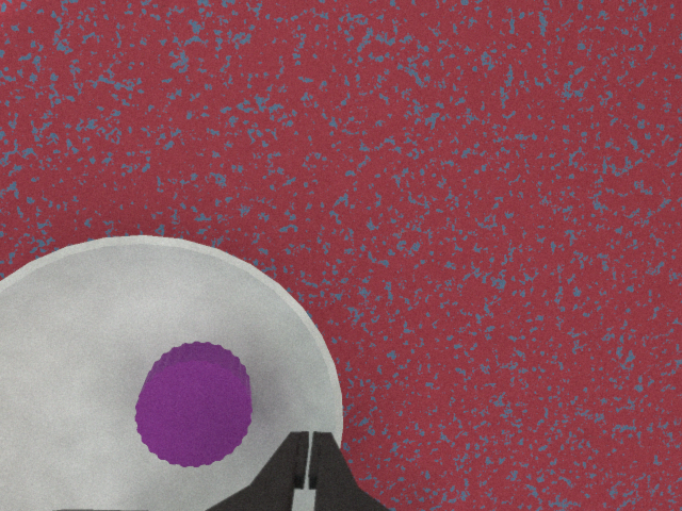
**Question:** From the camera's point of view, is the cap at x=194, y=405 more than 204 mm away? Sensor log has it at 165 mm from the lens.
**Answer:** No

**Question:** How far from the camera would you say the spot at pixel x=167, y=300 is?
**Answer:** 174 mm

